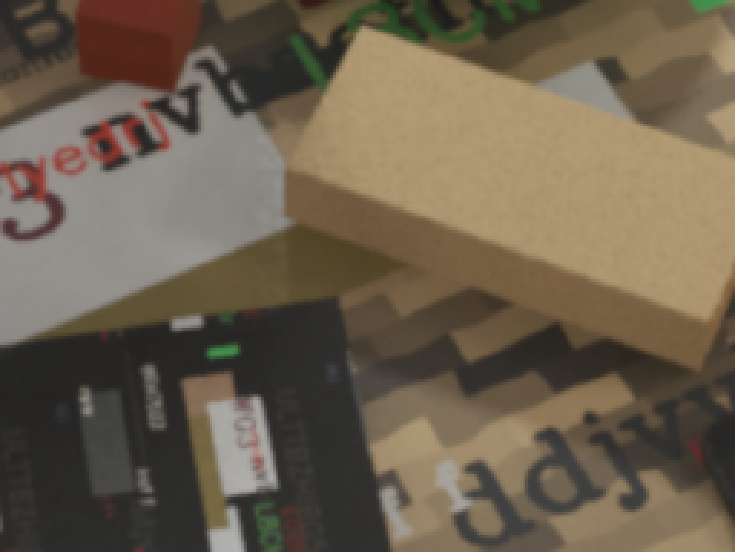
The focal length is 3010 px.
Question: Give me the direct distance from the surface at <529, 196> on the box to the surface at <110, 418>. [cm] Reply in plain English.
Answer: Roughly 14.8 centimetres.

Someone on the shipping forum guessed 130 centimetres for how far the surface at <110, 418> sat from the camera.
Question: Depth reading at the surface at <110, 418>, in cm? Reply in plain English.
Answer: 91.6 centimetres, roughly.

